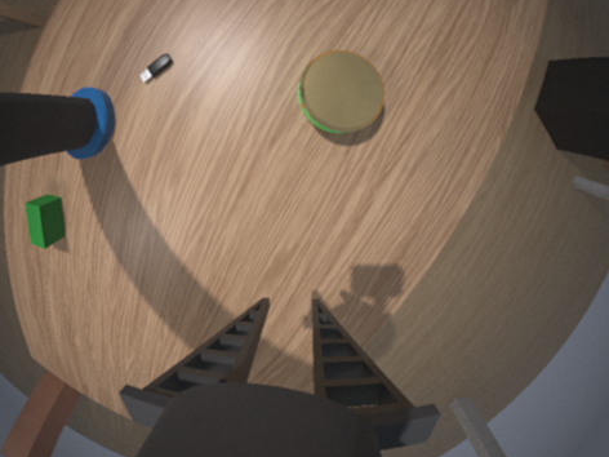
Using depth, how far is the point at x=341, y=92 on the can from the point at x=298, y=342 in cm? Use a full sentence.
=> In the real scene, the point at x=341, y=92 on the can and the point at x=298, y=342 are separated by 33.5 centimeters, point to point.
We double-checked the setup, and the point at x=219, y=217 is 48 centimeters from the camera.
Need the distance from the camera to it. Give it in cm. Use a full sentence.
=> Seen from the camera, the point at x=219, y=217 lies at a depth of 48 centimeters.
